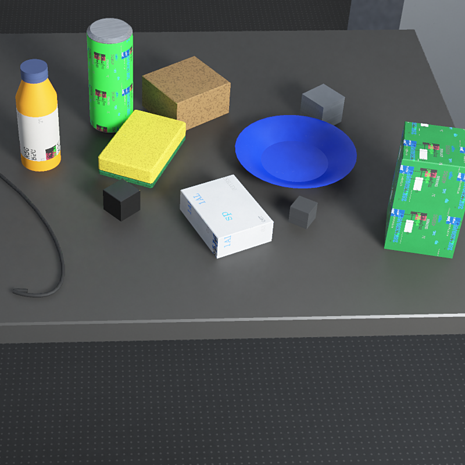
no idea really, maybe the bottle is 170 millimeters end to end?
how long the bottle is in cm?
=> About 13.5 cm.
